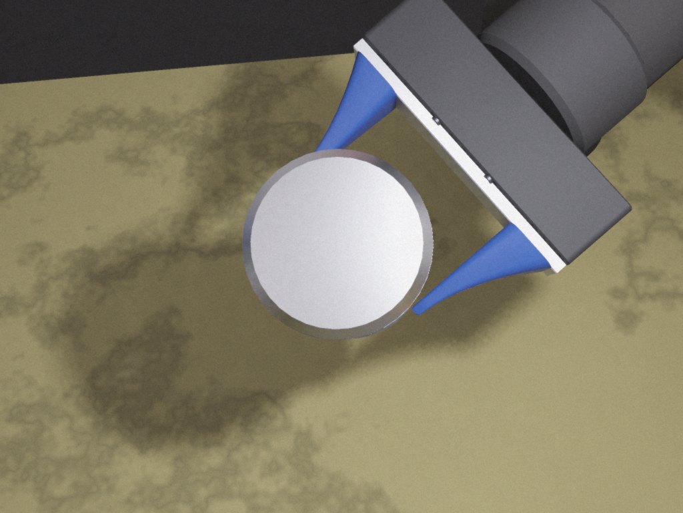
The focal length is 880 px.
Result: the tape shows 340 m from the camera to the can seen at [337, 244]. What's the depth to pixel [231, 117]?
724 millimetres

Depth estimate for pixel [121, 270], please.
648 millimetres

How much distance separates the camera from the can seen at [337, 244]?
340 m can't be right. It looks like about 336 millimetres.

